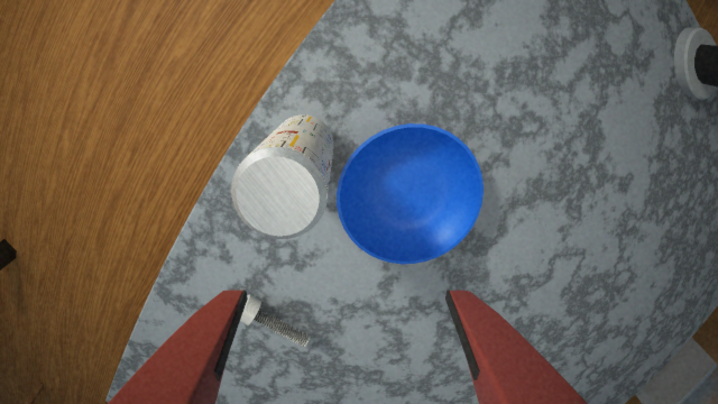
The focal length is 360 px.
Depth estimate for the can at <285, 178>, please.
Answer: Approximately 18 centimeters
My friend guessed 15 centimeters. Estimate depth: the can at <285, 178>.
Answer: Approximately 18 centimeters
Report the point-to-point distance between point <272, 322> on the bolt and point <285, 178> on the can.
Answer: Approximately 23.1 centimeters
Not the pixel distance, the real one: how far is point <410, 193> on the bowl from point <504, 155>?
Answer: Approximately 9.9 centimeters
